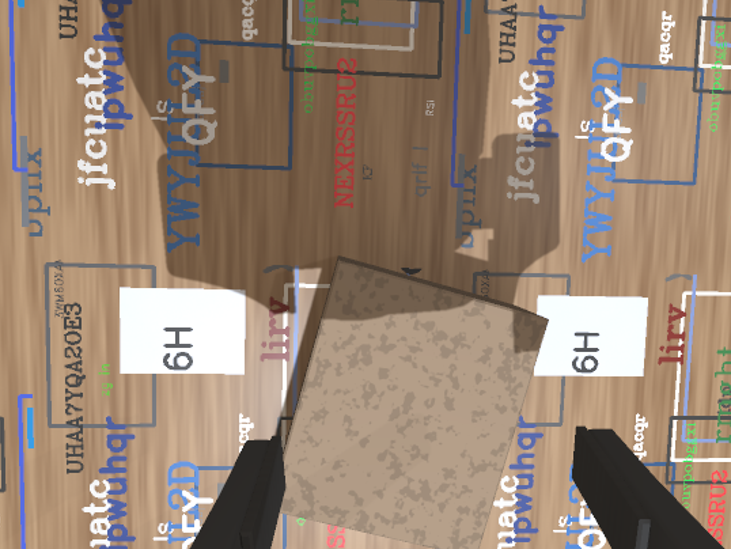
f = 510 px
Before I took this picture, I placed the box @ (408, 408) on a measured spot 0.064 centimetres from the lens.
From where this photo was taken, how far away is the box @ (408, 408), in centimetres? About 16.3 centimetres, going by the photo. Is 0.064 centimetres a typo?
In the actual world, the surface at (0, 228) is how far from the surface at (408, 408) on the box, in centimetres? 15.8 centimetres
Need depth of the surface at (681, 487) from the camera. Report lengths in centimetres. 20.8 centimetres
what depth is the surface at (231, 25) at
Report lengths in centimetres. 18.3 centimetres
